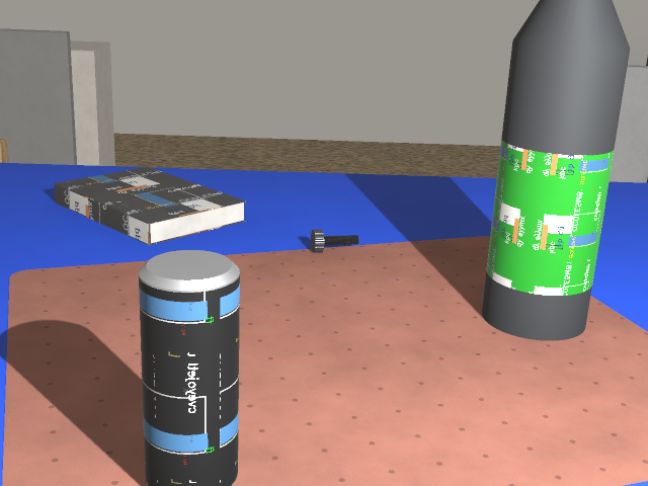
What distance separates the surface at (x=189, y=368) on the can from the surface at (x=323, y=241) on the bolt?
0.424 m
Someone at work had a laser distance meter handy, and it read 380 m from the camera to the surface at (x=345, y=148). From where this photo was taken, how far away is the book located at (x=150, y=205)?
0.915 m
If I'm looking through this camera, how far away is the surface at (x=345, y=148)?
Roughly 5.091 m. The 380 m figure must have the wrong number or unit.
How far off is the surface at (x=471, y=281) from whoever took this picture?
0.804 m
